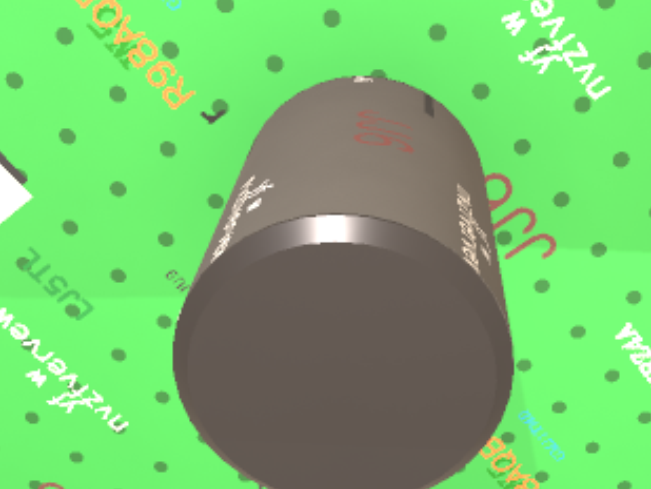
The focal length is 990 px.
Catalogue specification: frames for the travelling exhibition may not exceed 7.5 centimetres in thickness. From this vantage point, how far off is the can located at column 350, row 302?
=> 20.3 centimetres.
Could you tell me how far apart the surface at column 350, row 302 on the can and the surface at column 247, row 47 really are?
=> 11.8 centimetres.
